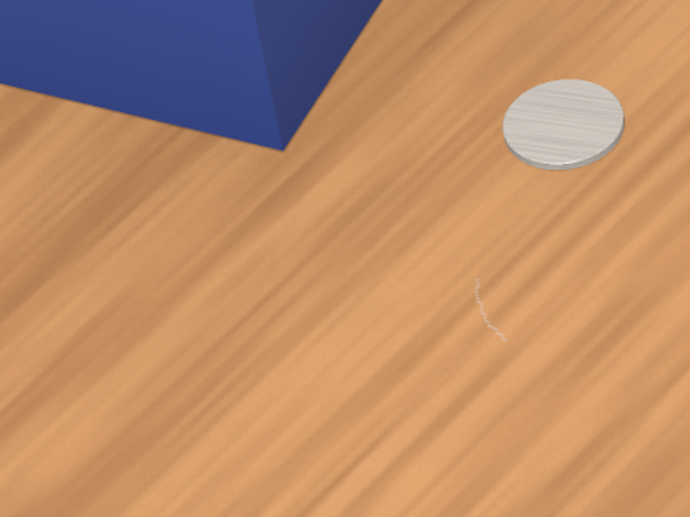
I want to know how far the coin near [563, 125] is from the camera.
104.9 centimetres.
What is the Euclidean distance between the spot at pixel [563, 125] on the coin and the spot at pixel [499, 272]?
Just about 4 centimetres.
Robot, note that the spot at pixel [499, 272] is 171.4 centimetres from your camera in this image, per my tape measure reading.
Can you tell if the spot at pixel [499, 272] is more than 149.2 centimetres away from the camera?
Yes
